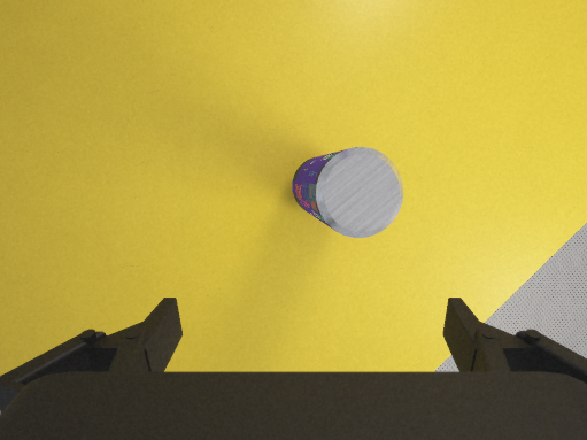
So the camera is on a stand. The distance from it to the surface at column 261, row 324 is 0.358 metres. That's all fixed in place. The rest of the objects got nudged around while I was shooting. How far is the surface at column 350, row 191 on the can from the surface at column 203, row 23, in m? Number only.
0.209
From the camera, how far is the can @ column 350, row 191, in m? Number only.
0.215
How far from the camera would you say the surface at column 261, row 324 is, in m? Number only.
0.358
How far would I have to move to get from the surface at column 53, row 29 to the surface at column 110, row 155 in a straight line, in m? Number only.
0.102
